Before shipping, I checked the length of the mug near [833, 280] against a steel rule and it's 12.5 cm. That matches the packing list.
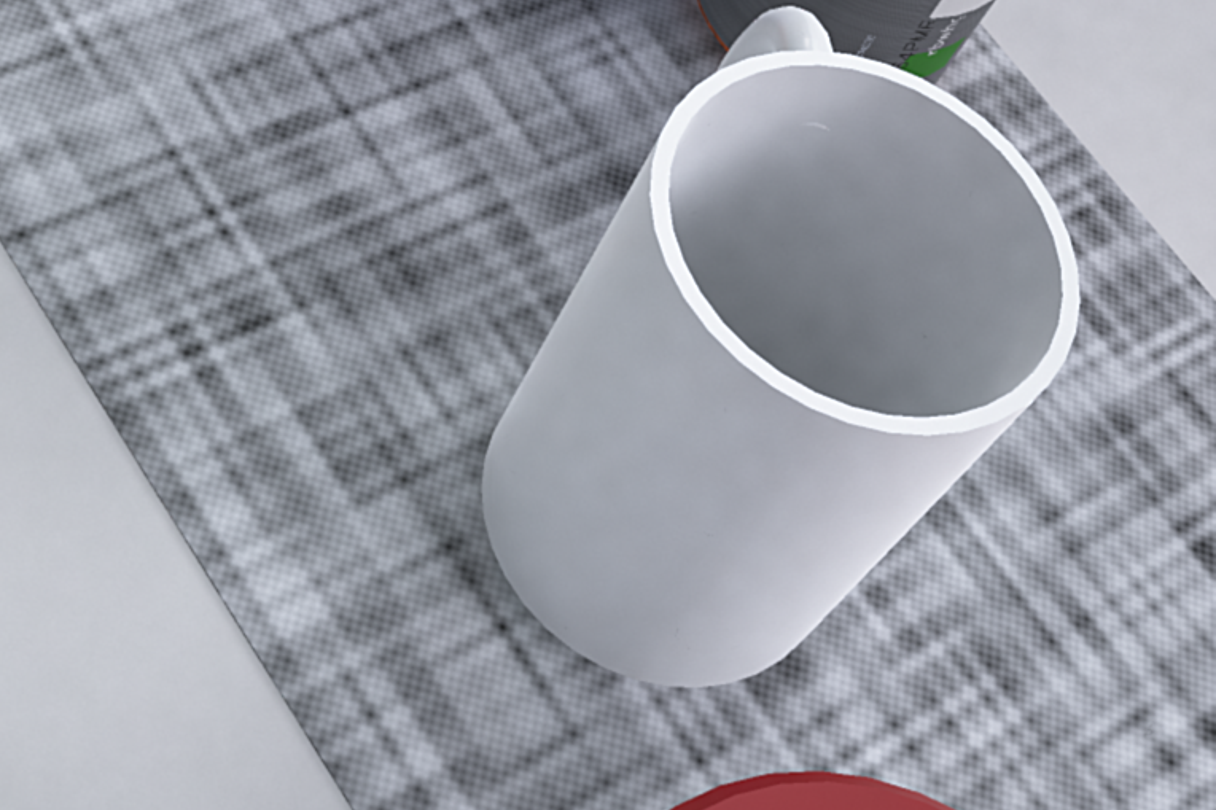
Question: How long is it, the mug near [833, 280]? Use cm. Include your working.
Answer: Physical span ≈ 12.5 cm (as stated)
There's nothing to calculate: the length is 12.5 cm.
